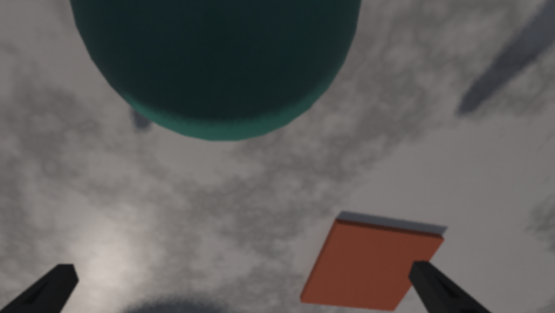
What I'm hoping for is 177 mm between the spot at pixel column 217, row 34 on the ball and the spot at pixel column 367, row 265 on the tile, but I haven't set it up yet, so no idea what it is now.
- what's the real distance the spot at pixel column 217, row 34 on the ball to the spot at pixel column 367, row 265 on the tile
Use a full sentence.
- The Euclidean distance from the spot at pixel column 217, row 34 on the ball to the spot at pixel column 367, row 265 on the tile measures 136 mm.
